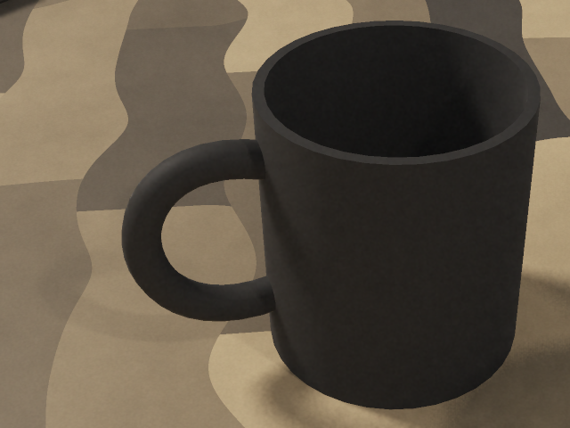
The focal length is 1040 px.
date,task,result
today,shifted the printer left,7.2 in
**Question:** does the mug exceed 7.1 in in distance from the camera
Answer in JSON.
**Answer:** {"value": true}

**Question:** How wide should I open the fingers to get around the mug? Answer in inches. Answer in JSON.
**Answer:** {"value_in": 3.9}

